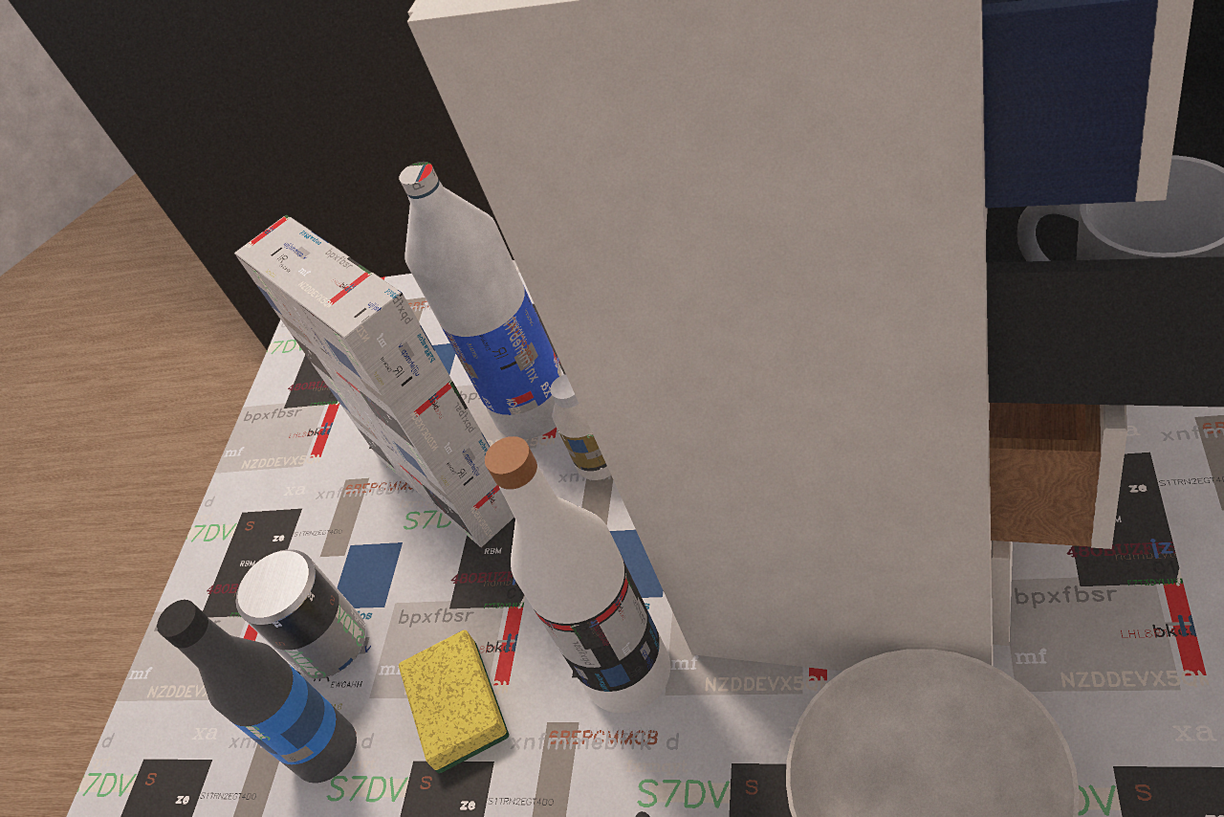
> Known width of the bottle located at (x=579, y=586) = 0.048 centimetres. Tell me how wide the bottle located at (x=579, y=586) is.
I think there's been a mix-up: it looks like 7.2 centimetres, not 0.048 centimetres.
